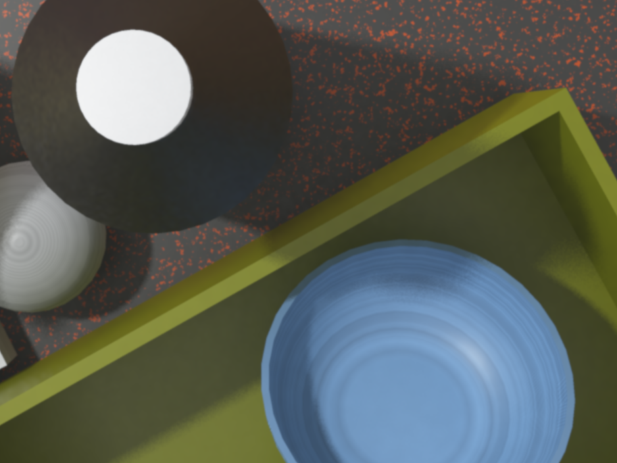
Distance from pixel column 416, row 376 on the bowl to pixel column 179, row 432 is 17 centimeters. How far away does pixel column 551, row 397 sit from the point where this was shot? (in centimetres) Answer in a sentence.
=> The camera sees pixel column 551, row 397 at a depth of 91 centimeters.
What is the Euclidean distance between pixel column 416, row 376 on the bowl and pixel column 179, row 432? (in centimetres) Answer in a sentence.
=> The straight-line distance between pixel column 416, row 376 on the bowl and pixel column 179, row 432 is 17 centimeters.
